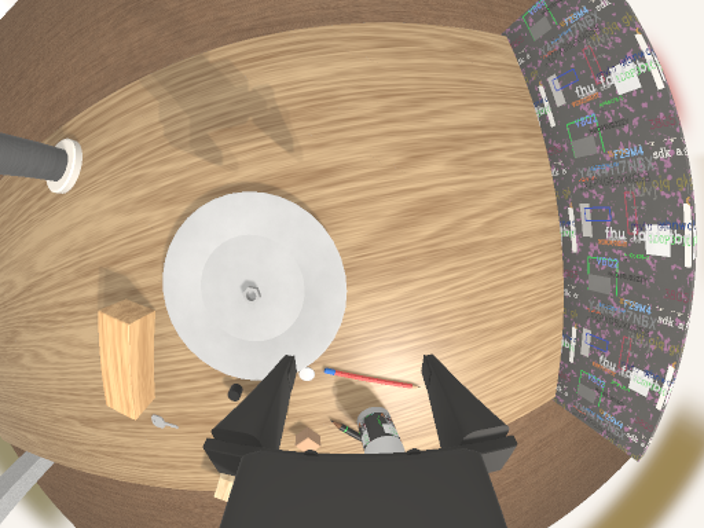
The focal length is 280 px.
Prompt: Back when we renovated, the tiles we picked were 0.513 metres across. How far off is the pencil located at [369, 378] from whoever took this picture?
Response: 0.356 metres.

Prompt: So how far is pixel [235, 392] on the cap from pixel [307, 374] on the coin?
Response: 0.101 metres.

